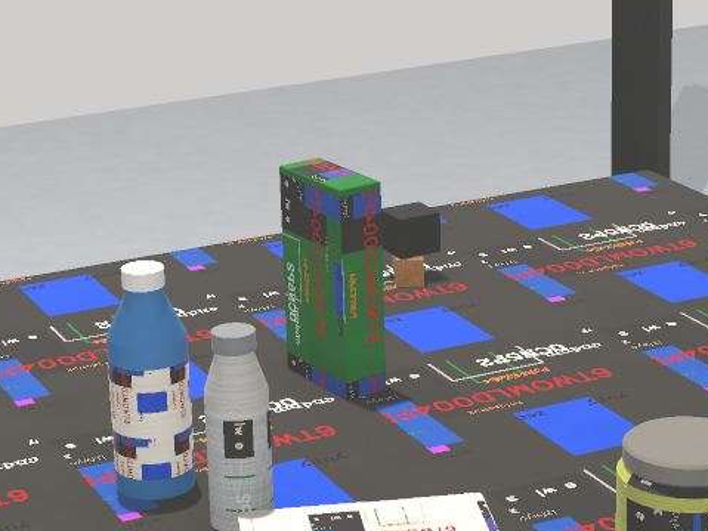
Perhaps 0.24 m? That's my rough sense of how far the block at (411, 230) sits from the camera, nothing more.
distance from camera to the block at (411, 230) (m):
1.97
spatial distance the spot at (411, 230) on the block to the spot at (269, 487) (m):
0.51
